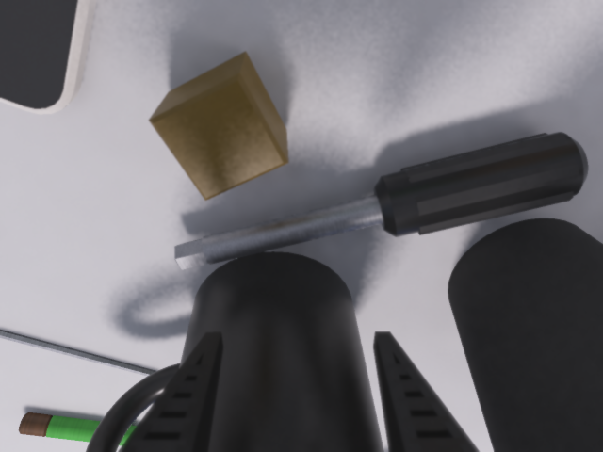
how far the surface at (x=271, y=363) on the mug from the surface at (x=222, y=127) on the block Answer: Roughly 6.3 cm
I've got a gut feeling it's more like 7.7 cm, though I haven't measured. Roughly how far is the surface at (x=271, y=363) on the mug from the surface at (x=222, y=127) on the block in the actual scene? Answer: Roughly 6.3 cm
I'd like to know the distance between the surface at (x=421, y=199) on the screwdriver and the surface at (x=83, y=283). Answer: Roughly 12.6 cm
